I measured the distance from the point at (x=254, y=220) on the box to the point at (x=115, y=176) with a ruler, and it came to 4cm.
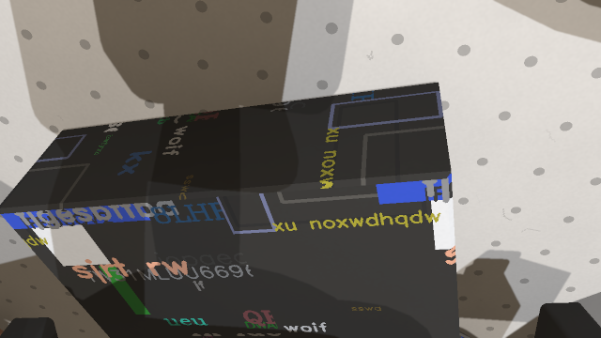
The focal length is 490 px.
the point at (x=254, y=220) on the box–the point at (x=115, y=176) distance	4cm
